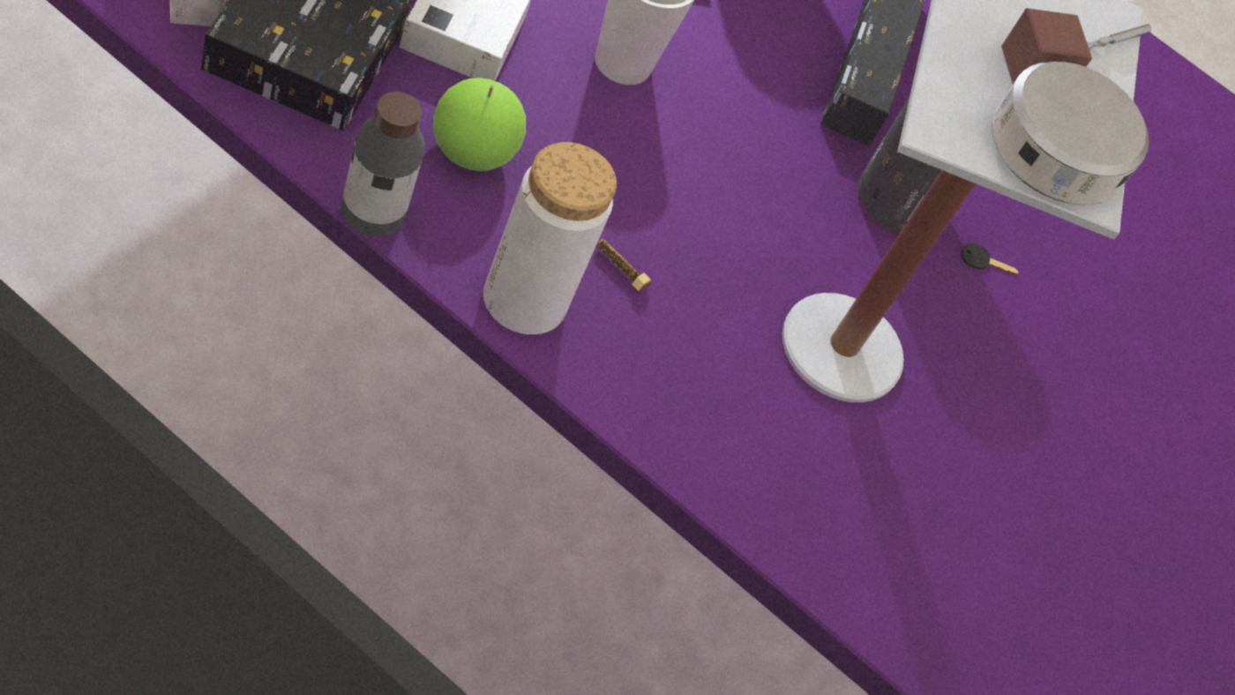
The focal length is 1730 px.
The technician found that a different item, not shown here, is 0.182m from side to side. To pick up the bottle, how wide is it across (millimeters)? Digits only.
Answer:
46
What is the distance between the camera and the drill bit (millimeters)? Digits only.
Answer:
1080
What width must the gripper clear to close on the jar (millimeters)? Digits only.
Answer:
59
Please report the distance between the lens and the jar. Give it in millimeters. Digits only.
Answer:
1122
